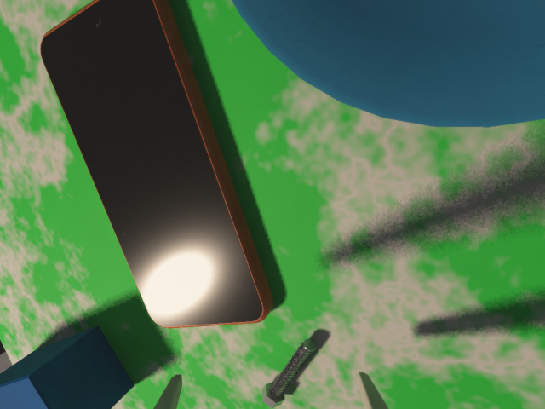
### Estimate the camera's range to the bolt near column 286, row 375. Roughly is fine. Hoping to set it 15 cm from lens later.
I'd estimate 18 cm.

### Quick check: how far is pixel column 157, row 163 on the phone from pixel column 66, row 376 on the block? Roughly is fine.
13 cm

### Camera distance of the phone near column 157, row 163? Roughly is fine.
Estimated at 17 cm.

